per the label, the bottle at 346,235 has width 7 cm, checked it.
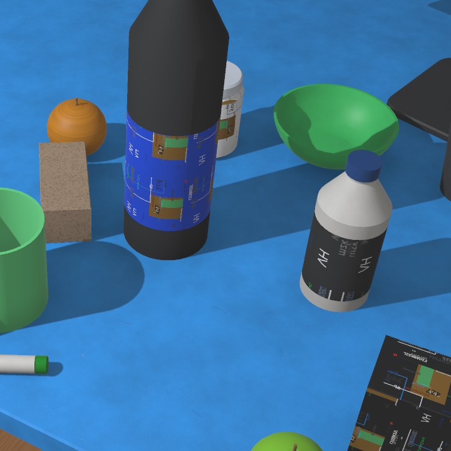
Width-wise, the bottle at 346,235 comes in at 7 cm.
